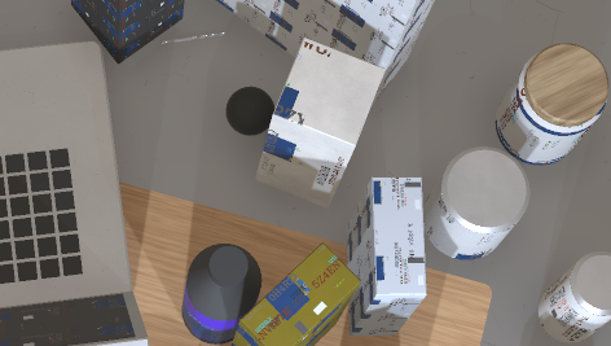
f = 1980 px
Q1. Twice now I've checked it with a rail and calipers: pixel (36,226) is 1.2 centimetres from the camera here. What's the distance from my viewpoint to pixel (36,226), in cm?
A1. It looks closer to 169 centimetres, so I'd double-check that 1.2 centimetres.

